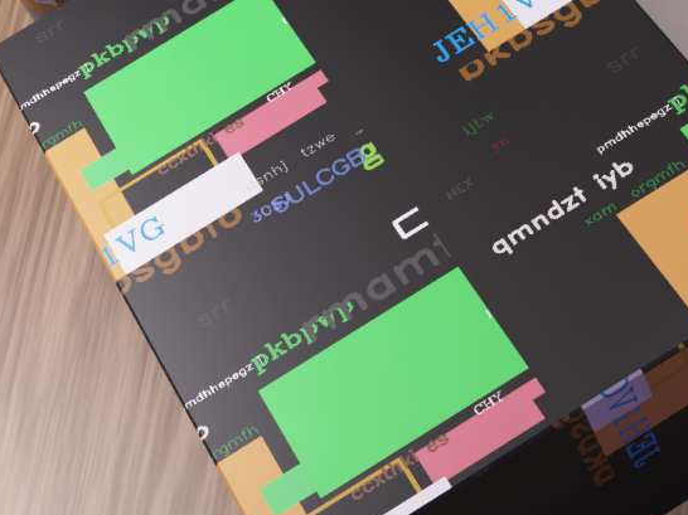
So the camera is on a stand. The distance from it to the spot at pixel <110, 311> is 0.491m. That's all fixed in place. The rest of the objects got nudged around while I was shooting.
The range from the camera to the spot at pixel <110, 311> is 0.491m.
